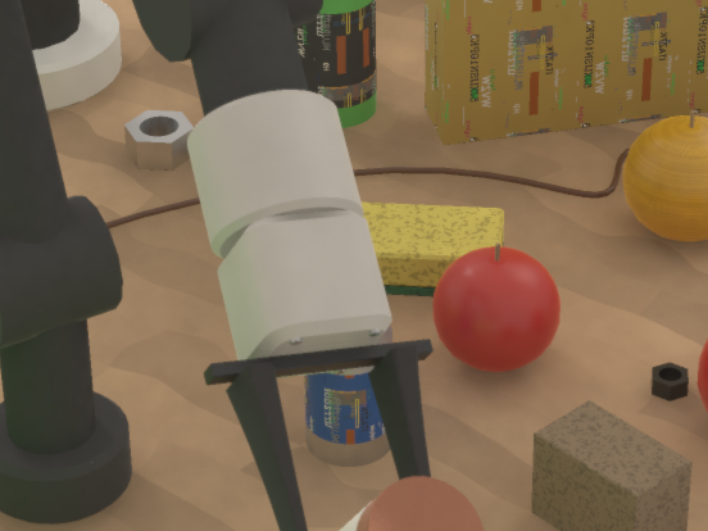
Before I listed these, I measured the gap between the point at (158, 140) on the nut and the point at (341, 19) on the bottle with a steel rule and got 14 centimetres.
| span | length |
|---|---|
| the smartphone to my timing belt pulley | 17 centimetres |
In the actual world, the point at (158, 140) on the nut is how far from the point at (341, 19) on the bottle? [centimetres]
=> 14 centimetres
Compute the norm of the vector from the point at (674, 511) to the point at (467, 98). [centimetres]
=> 41 centimetres
